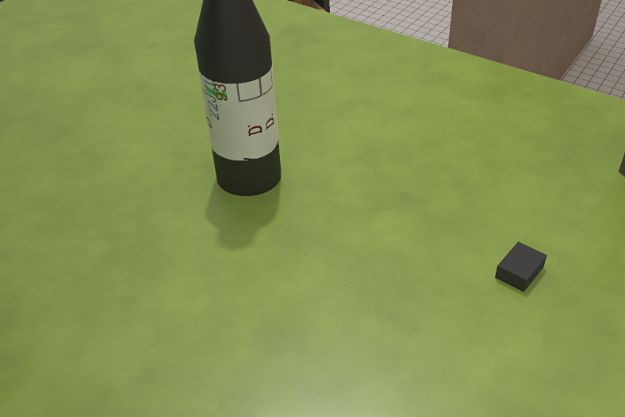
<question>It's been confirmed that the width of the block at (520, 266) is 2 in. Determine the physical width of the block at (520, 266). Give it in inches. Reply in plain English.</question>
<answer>Width-wise, the block at (520, 266) comes in at 2 in.</answer>
